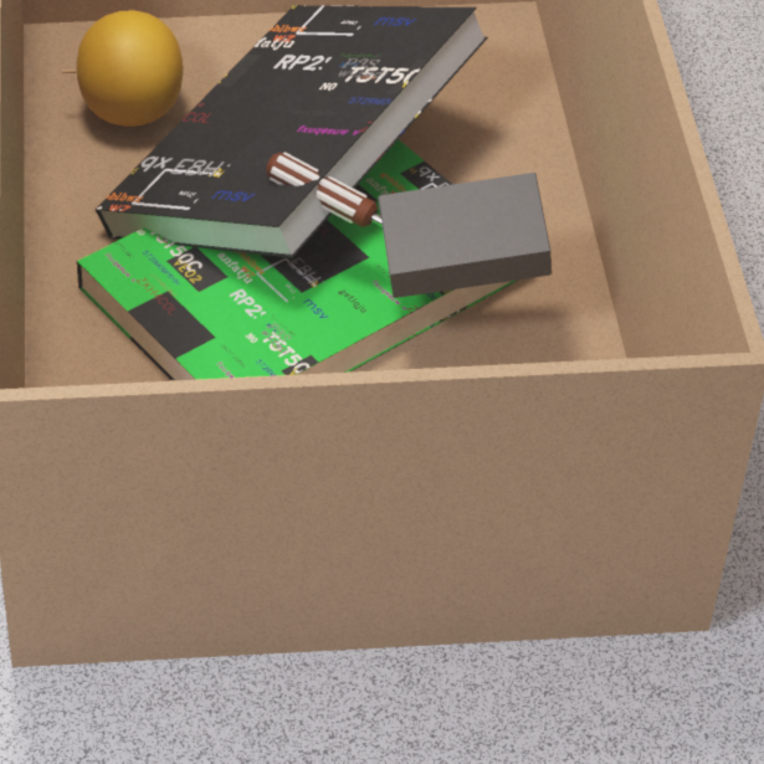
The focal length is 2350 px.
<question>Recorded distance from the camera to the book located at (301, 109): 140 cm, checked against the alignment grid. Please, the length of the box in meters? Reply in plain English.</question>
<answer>It's 0.09 m long.</answer>
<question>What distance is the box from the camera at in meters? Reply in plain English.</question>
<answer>1.29 m.</answer>
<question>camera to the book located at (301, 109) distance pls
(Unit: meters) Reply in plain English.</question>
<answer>According to the information above, 1.4 m.</answer>
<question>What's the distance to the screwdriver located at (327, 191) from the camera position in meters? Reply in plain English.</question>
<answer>The camera is 1.33 m from the screwdriver located at (327, 191).</answer>
